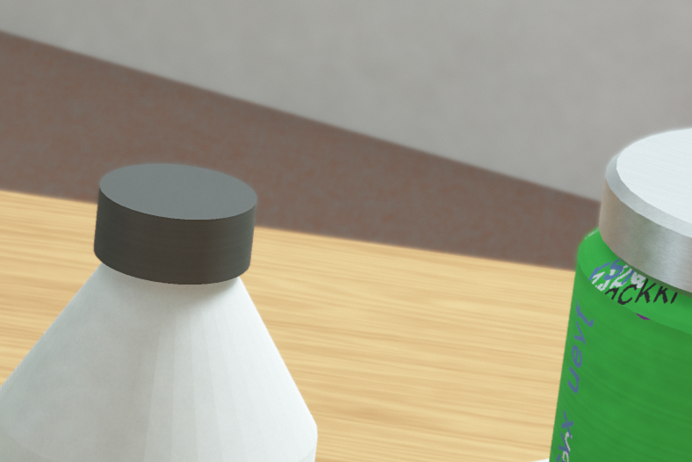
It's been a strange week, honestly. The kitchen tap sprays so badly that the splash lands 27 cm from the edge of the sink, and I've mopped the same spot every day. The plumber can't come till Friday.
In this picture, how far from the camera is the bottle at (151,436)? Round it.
Around 76 cm.
